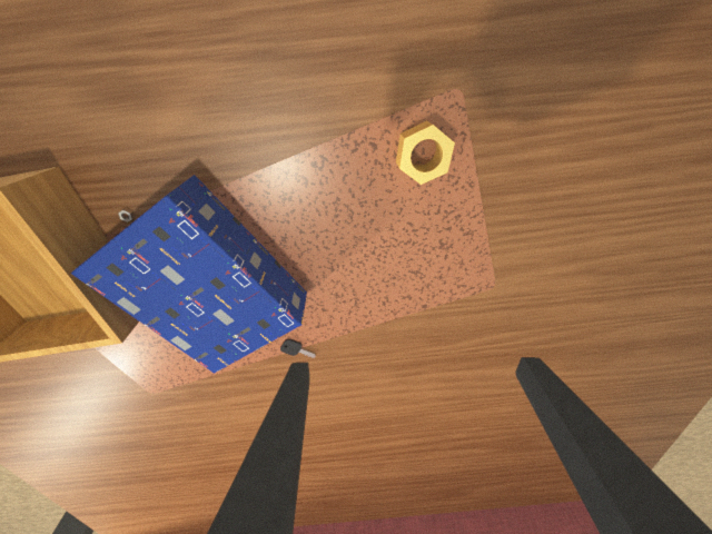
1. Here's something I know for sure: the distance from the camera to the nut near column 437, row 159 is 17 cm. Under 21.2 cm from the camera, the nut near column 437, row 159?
Yes.
